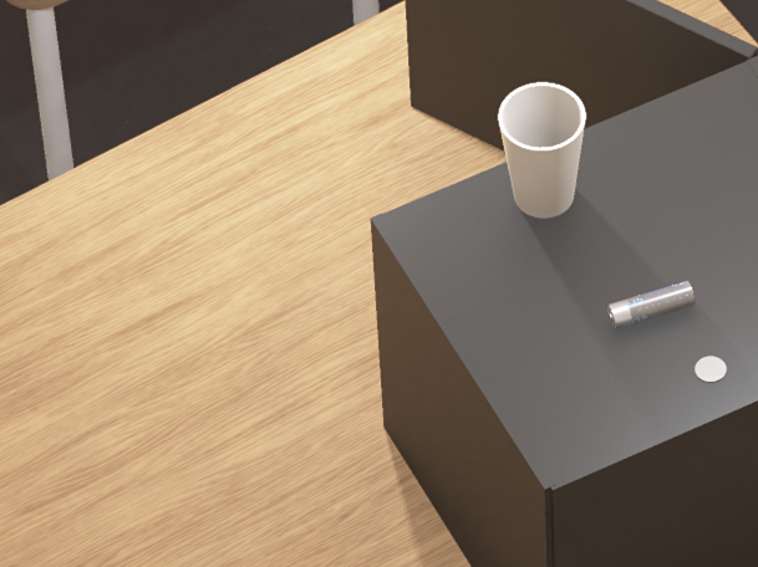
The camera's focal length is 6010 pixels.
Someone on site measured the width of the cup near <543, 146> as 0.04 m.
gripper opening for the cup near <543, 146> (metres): 0.04
